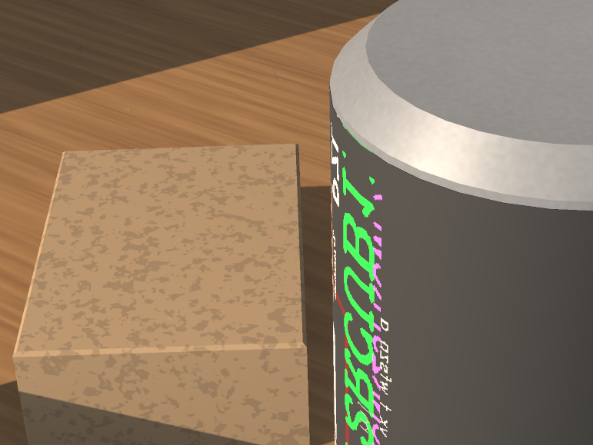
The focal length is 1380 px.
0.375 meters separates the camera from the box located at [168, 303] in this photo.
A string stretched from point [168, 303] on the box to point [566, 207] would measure 0.216 meters.
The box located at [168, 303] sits 0.375 meters from the camera.
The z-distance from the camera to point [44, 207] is 0.488 meters.
